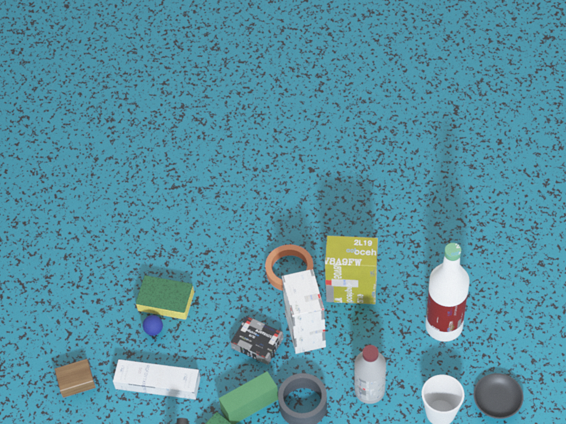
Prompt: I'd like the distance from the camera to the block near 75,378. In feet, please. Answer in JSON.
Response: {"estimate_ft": 8.9}

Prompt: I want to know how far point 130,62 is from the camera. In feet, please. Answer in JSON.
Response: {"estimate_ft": 10.4}

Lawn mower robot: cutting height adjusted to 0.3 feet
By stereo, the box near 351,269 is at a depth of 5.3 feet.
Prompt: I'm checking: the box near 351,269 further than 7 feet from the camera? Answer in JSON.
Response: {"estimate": false}

